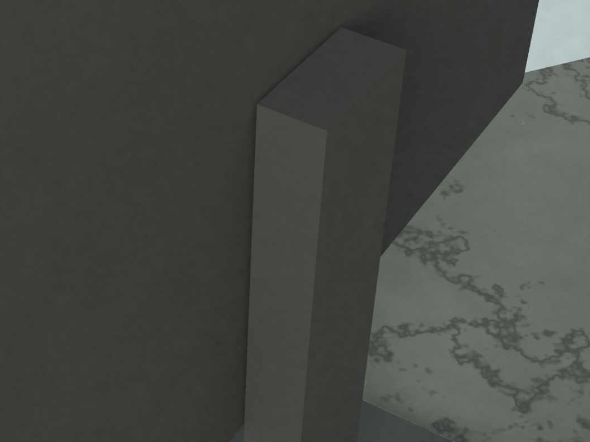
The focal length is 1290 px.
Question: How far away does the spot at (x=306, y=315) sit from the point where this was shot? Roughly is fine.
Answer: about 18 inches

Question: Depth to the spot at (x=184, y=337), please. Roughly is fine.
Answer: about 17 inches

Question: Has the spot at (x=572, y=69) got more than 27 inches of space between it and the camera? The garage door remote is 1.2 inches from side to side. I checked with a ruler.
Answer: yes

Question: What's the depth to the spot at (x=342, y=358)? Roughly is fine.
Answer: about 19 inches

